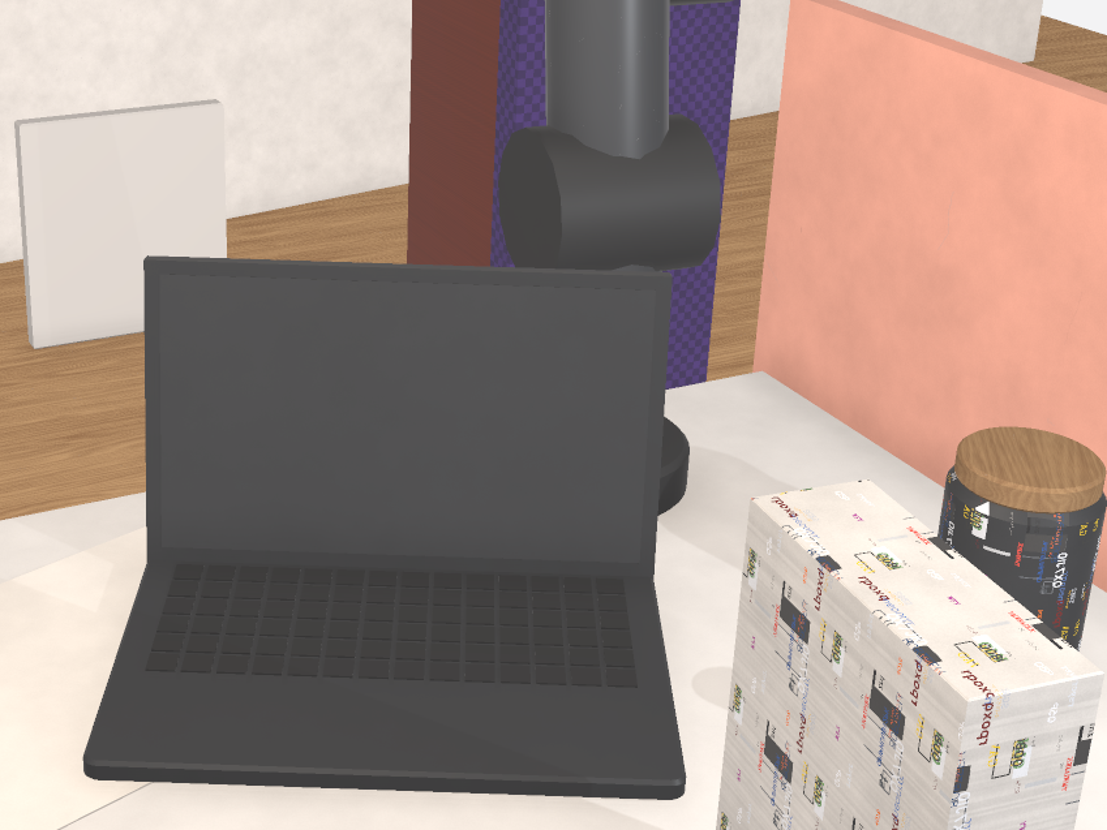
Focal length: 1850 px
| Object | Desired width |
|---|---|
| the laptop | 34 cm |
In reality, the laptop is 30 cm wide.
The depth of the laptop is 109 cm.
